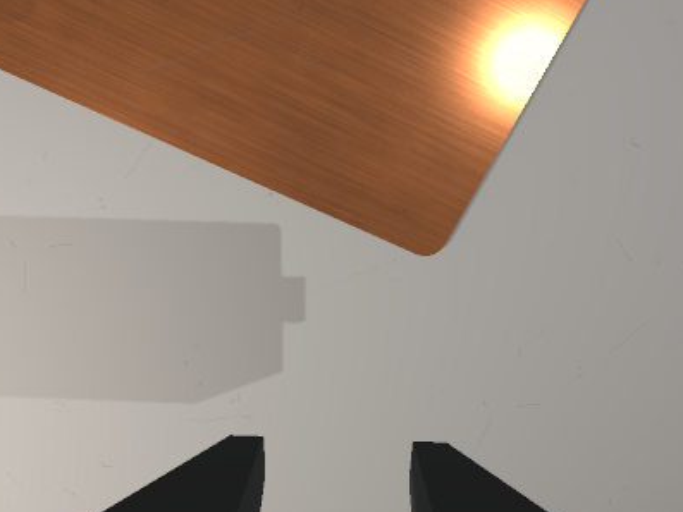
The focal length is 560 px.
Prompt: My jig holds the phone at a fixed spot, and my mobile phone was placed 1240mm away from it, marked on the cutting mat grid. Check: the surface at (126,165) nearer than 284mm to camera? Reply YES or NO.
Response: YES

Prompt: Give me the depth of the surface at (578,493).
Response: 296mm

